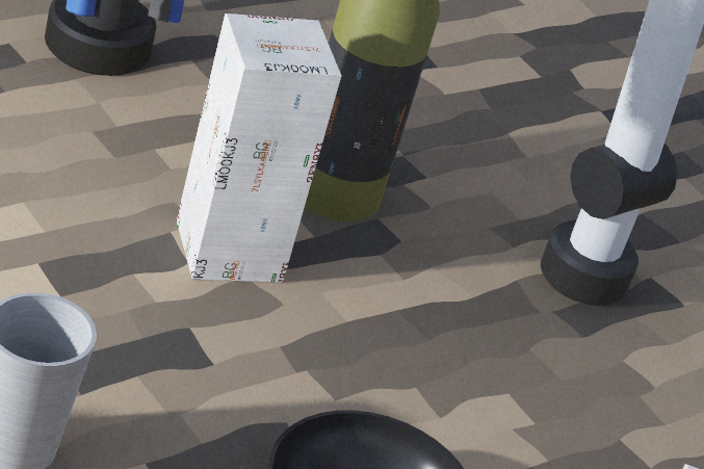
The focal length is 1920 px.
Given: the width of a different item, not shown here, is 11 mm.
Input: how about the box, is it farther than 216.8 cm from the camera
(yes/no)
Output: no
